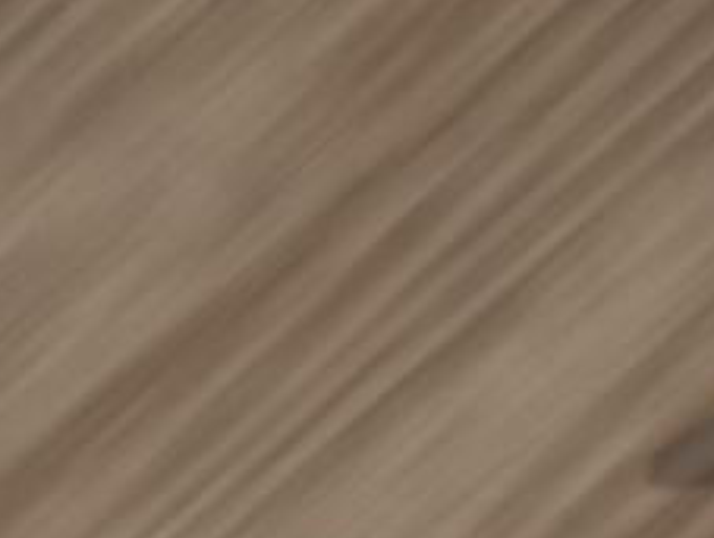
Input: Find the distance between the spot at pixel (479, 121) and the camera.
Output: 122mm
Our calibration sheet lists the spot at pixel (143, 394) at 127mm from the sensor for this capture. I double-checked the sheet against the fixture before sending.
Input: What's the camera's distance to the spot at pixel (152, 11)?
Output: 124mm
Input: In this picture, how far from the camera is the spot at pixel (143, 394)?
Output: 127mm
